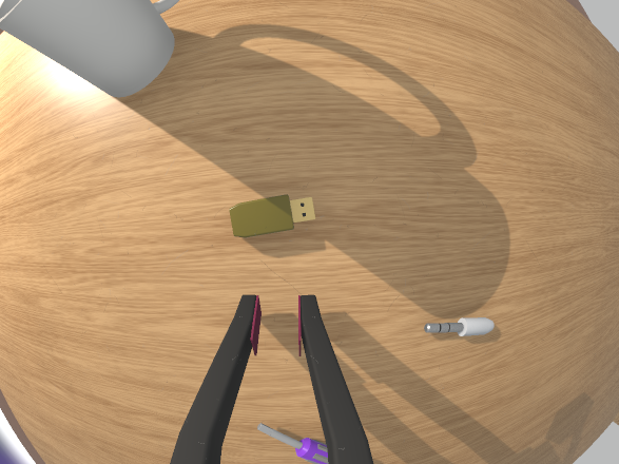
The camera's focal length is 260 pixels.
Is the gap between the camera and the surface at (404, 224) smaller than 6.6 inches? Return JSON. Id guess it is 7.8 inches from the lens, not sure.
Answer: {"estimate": true}
